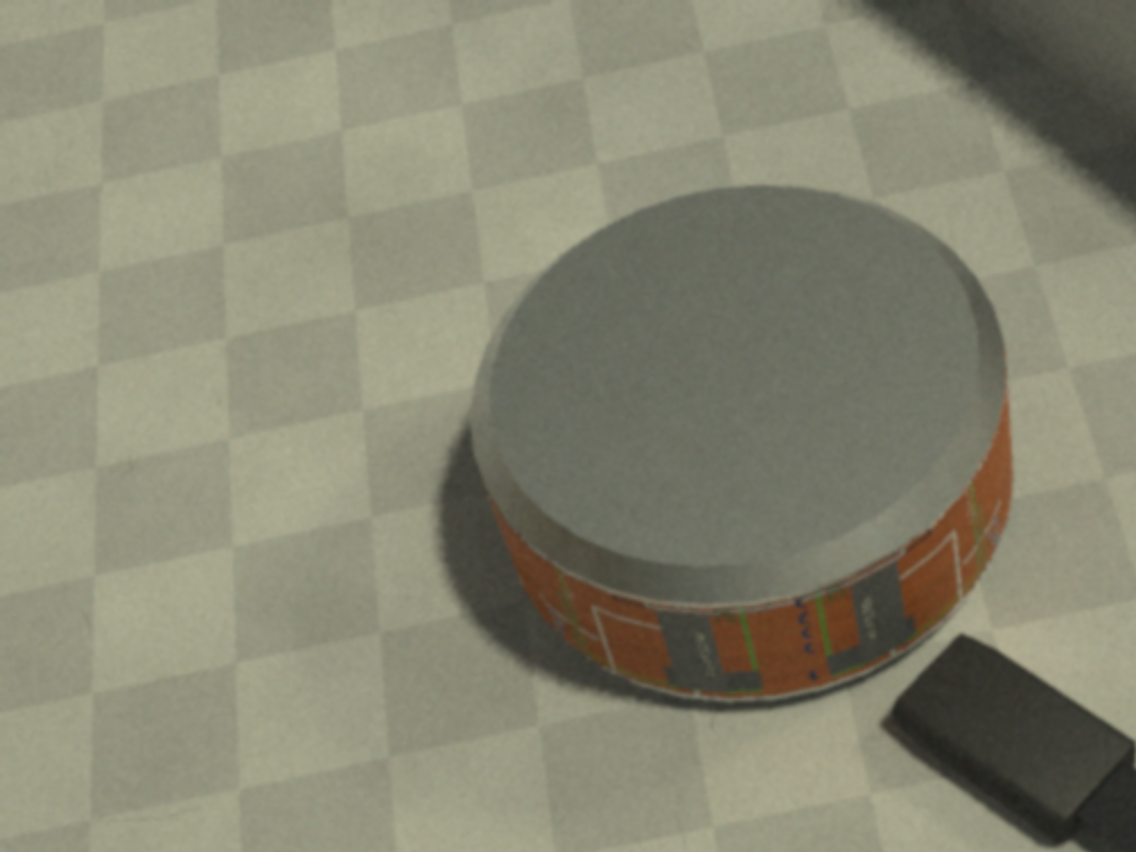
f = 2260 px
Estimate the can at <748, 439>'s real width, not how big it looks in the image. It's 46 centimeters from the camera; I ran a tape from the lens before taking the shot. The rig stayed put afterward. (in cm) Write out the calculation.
Depth ≈ 46.0 cm (your figure)
Edge pixels: (480, 470), (1008, 417)
Span in the image = √((1008 − 480)² + (470 − 417)²) = 531 px
Physical span = depth × span in the image ÷ focal length = 46.0 × 531 ÷ 2260 = 10.8 cm
